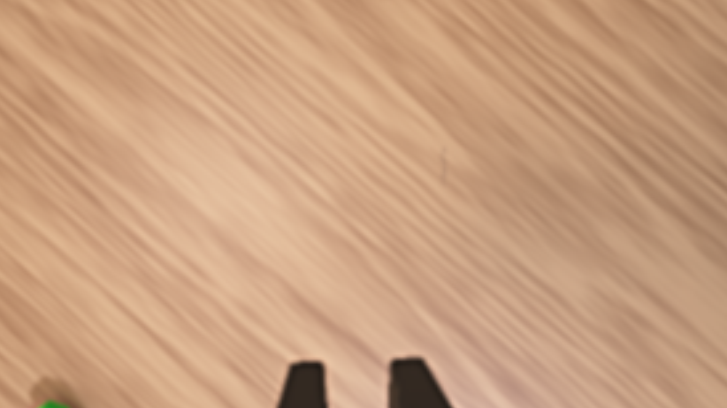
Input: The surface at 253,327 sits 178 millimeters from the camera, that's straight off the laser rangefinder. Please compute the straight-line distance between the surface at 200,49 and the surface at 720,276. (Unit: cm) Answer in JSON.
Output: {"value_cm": 12.9}
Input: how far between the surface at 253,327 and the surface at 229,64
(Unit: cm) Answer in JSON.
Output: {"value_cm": 6.5}
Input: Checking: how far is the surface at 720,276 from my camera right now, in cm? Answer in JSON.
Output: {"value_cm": 16.7}
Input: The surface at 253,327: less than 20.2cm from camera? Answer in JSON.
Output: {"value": true}
